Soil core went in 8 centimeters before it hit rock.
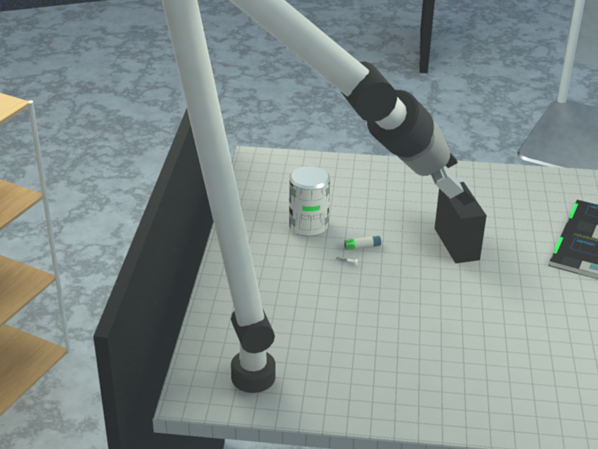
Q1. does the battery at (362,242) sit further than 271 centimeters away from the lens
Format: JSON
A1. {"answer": false}

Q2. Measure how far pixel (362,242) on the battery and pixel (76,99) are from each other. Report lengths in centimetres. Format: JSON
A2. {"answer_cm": 264}

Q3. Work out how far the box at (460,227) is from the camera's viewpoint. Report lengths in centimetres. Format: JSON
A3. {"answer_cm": 176}

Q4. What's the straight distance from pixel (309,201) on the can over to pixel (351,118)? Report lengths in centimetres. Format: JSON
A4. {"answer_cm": 231}

